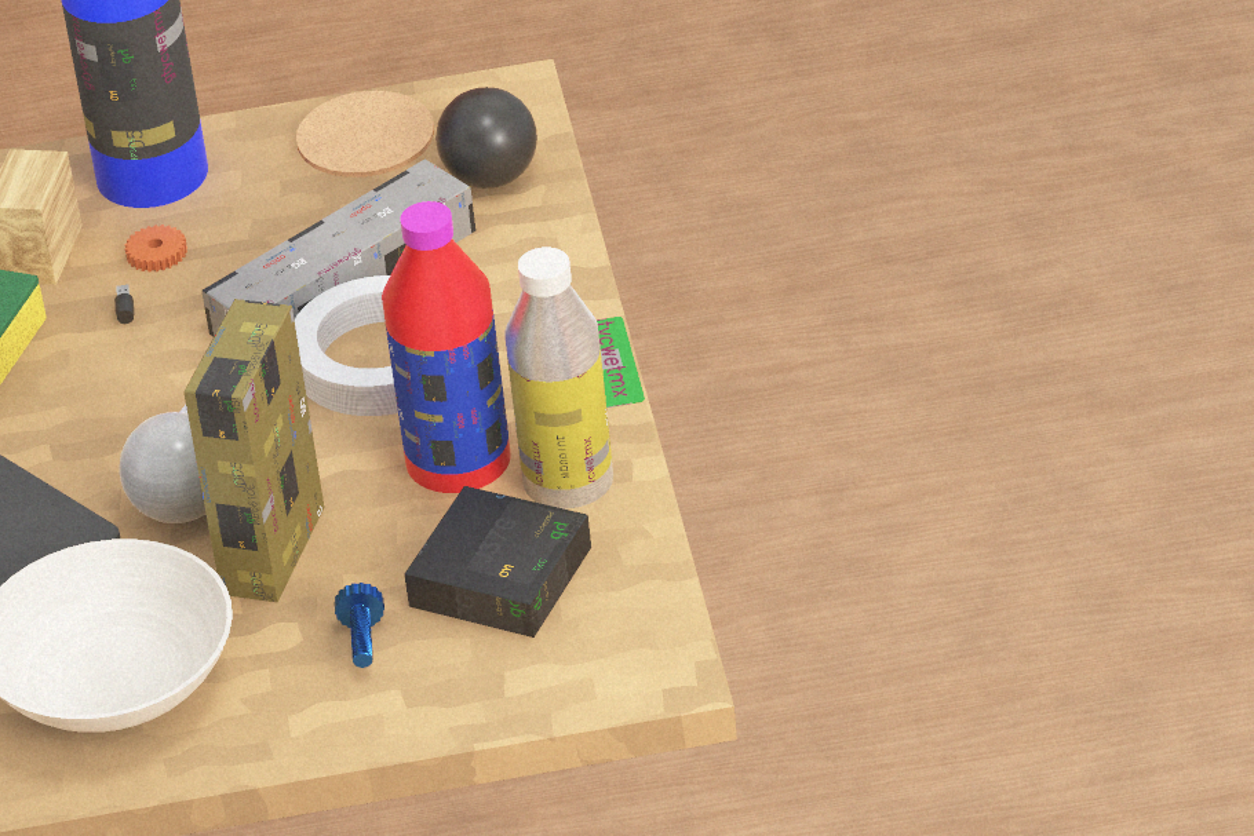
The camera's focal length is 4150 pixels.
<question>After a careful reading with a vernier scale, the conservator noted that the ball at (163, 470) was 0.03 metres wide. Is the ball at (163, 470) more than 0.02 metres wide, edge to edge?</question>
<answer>yes</answer>
